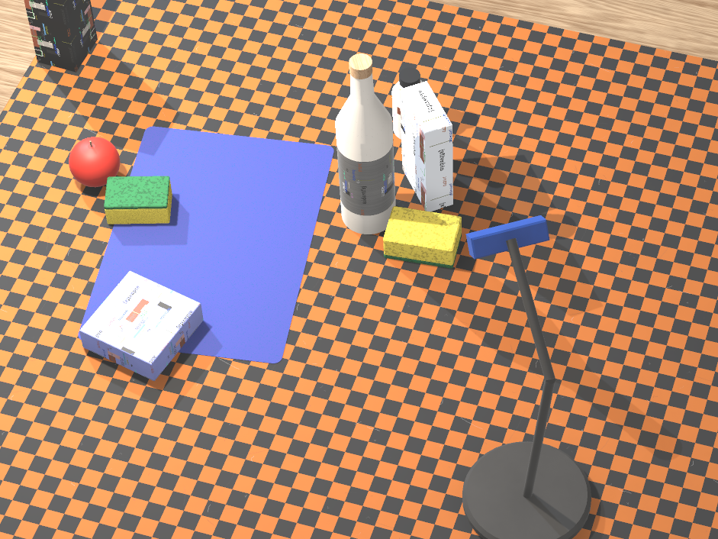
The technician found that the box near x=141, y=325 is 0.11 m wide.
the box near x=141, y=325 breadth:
0.11 m
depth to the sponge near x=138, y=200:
2.65 m
